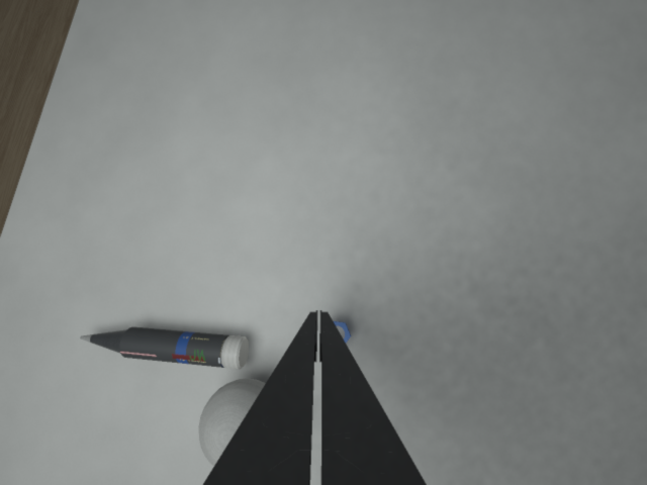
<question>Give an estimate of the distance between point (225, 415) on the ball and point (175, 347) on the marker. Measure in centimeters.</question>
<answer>About 5.1 centimeters.</answer>
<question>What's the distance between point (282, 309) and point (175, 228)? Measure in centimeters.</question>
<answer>Looks like 8.3 centimeters.</answer>
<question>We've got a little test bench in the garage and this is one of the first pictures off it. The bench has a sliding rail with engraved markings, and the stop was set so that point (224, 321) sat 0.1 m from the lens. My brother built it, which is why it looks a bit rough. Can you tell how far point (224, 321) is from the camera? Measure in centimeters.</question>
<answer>It's 10 centimeters, as stated.</answer>
